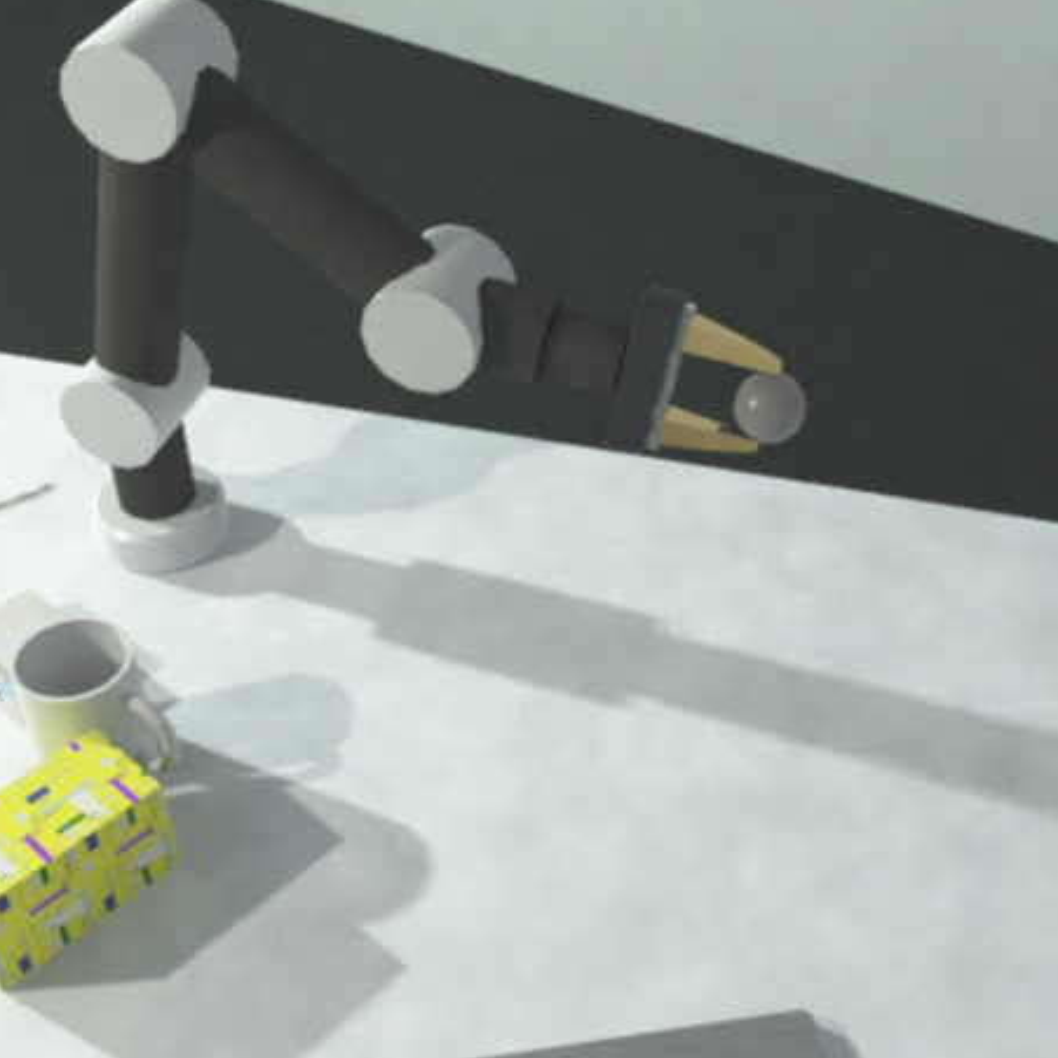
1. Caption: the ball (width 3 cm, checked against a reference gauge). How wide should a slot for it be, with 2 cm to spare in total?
5 cm
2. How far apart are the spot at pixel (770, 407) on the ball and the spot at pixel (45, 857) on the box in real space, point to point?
approx. 36 cm
